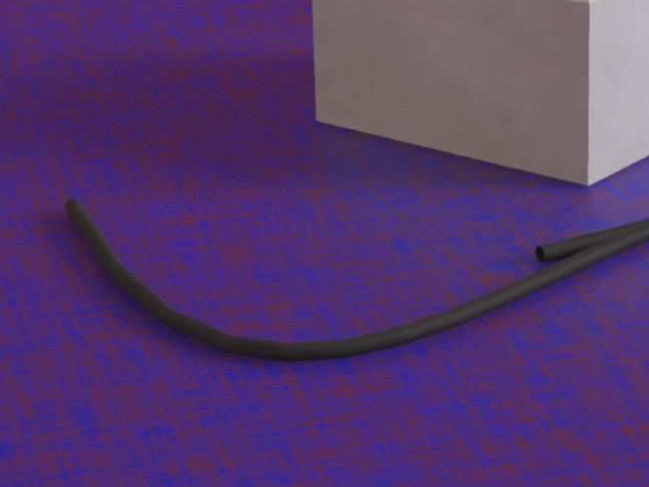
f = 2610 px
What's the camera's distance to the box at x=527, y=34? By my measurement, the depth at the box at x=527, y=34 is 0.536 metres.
0.536 metres
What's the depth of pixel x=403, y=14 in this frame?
0.556 metres
